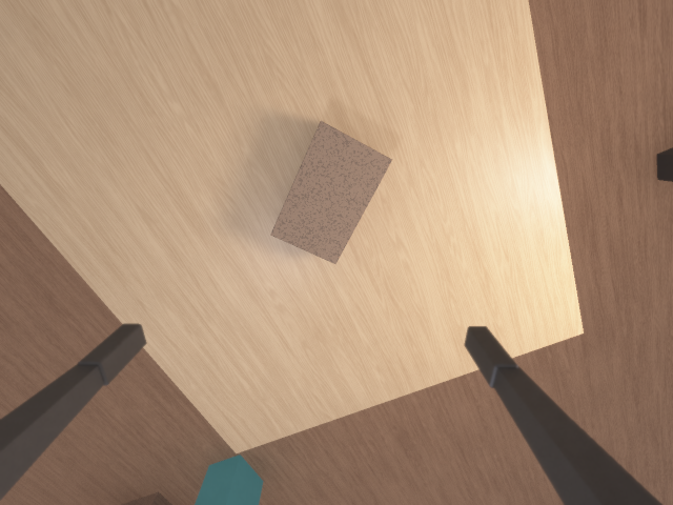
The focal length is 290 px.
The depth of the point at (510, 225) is 17.1 inches.
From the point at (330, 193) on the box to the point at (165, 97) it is 9.4 inches.
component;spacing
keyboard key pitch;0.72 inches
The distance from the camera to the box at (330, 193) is 14.5 inches.
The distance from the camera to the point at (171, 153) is 15.2 inches.
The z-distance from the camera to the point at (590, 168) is 44.1 inches.
